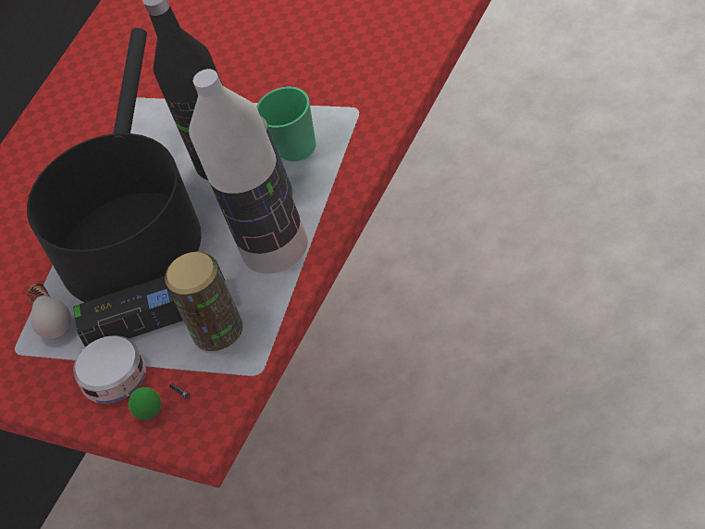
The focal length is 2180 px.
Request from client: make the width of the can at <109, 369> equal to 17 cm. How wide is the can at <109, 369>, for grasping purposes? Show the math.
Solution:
Depth ≈ 267.4 cm
Edges: (80, 386), (139, 353)
Span in the image = √((139 − 80)² + (386 − 353)²) = 68 px
True span = depth × span in the image / focal length = 267.4 × 68 / 2180 = 8.3 cm
